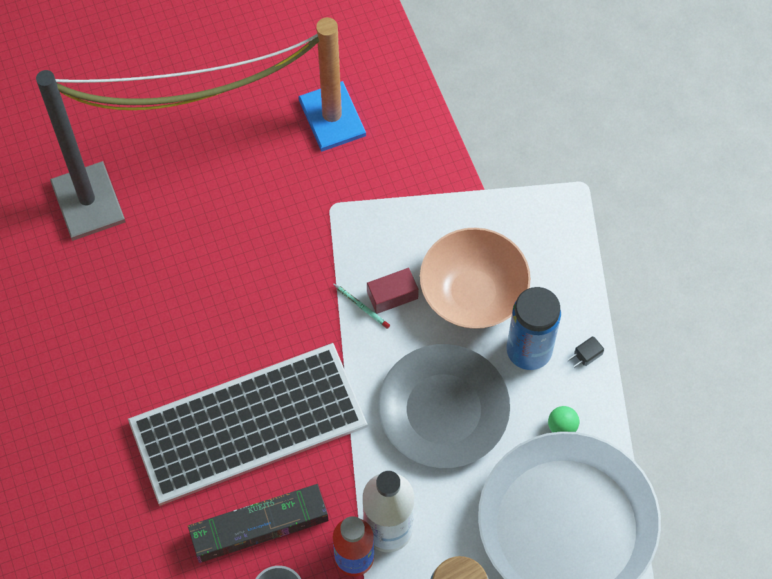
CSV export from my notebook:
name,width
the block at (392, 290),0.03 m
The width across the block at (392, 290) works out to 0.03 m.
